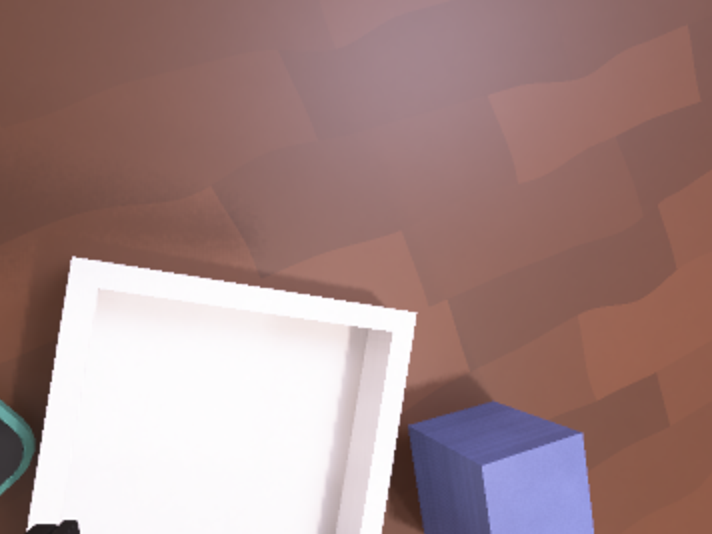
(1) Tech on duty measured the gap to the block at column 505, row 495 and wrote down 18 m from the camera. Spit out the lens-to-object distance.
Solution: I think there's been a mix-up: it looks like 18cm, not 18 m.
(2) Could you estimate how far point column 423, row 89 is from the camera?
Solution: Approximately 22.7cm
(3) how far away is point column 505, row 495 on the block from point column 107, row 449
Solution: Approximately 11.5cm
